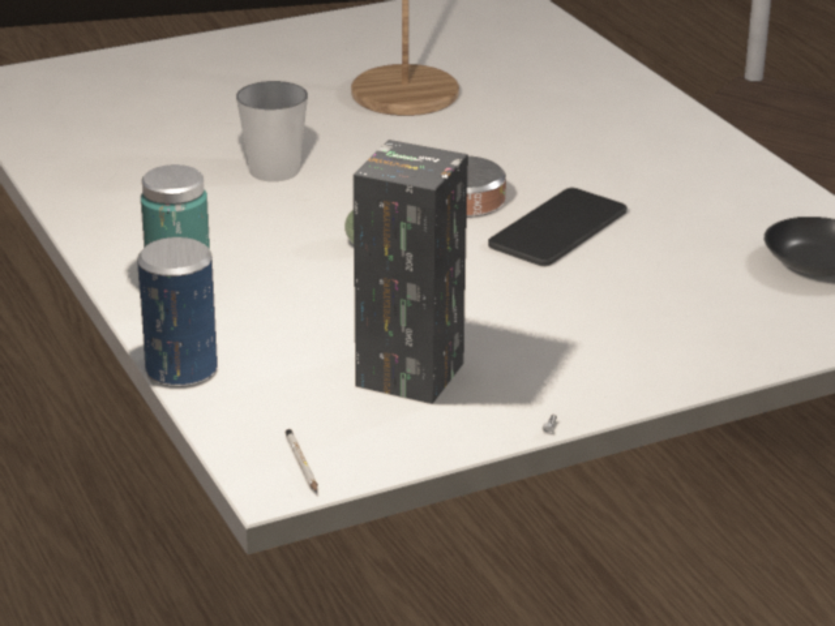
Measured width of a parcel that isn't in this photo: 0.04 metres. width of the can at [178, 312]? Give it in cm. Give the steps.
Depth ≈ 175.4 cm
Edge pixels: (141, 314), (214, 310)
Apparent span = √((214 - 141)² + (314 - 310)²) = 73 px
Focal length ≈ 1970 px
Real span = depth · apparent span / focal length = 175.4 · 73 / 1970 = 6.5 cm
